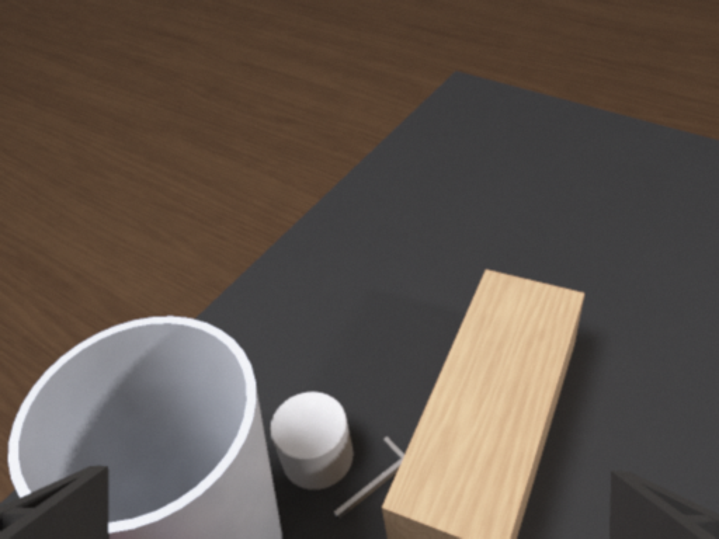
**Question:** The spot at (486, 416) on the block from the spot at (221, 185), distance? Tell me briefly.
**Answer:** 1362 millimetres

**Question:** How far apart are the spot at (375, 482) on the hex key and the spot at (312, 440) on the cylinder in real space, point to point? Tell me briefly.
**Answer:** roughly 38 millimetres

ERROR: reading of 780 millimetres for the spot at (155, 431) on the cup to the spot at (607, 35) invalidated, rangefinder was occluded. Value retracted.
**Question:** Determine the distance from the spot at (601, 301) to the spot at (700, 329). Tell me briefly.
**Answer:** Estimated: 51 millimetres.

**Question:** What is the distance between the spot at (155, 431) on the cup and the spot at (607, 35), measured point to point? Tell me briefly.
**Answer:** About 1878 millimetres.

